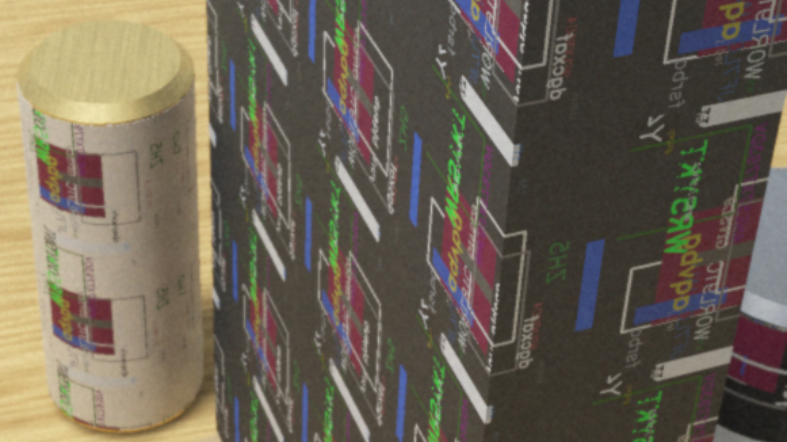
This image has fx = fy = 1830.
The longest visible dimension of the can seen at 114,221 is 13.8cm.
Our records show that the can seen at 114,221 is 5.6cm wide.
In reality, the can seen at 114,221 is 5.6cm wide.
